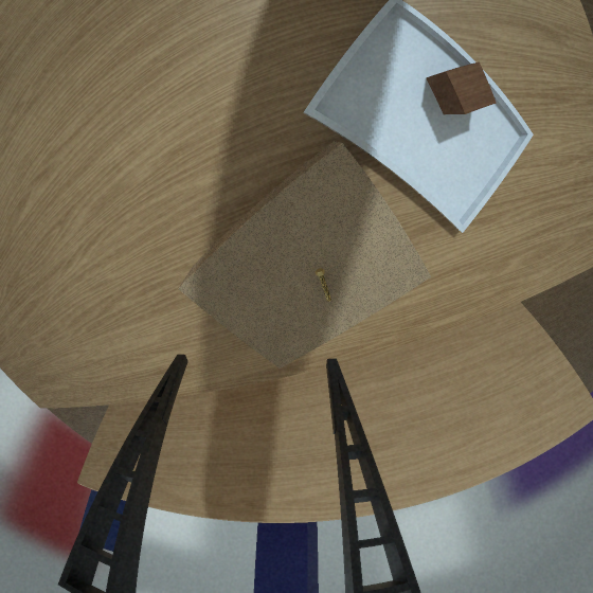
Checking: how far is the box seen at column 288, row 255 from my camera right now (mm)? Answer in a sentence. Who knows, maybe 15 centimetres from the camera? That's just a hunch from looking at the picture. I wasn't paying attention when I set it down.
The box seen at column 288, row 255 sits 201 millimeters from the camera.
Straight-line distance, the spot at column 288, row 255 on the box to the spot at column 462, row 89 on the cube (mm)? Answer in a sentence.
In the real scene, the spot at column 288, row 255 on the box and the spot at column 462, row 89 on the cube are separated by 189 millimeters, point to point.
